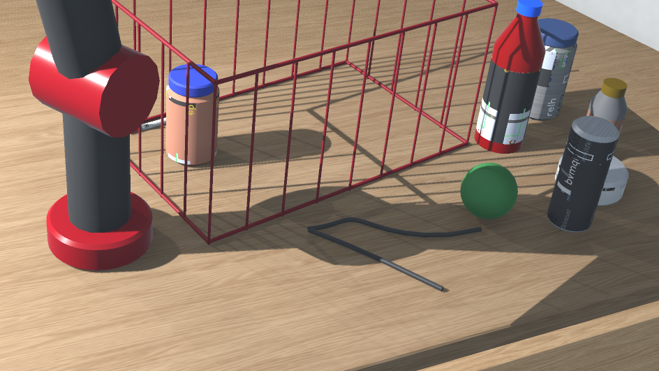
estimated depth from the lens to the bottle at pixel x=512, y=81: 124.4 centimetres
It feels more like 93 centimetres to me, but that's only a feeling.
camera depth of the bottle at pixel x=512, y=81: 124.4 centimetres
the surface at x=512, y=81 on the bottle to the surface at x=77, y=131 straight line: 55.7 centimetres
